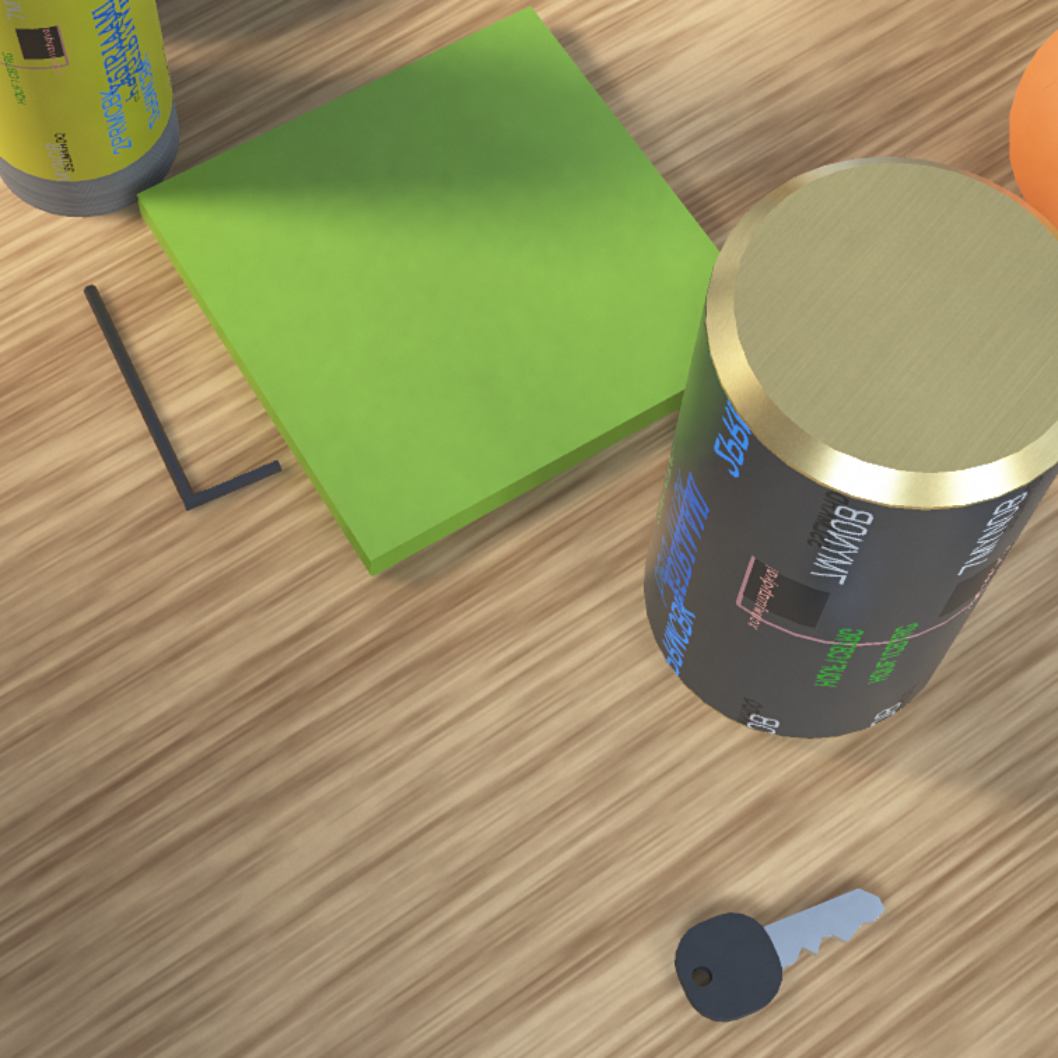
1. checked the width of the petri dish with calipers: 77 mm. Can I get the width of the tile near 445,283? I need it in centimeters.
10.8
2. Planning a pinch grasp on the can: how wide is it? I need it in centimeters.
6.5
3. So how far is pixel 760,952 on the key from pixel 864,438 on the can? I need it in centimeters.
13
